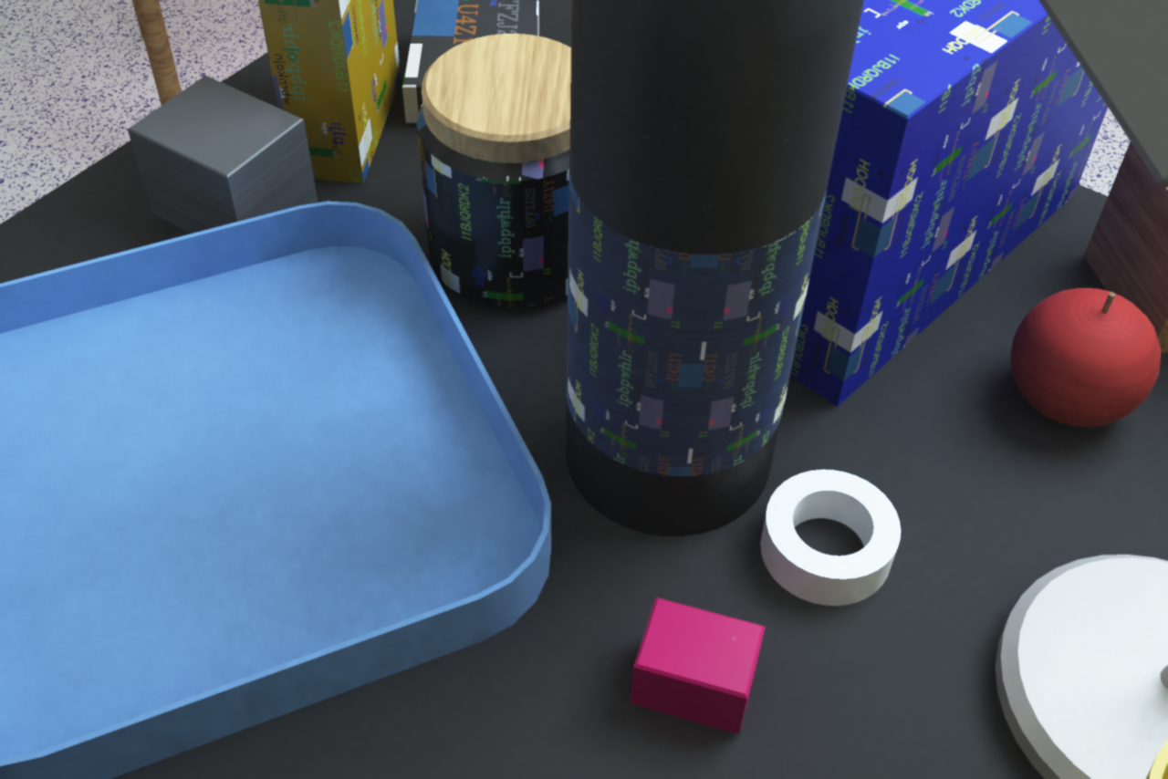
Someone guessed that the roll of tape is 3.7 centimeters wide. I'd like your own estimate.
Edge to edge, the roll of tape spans 5.1 centimeters.
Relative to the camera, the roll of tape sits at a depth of 50.8 centimeters.
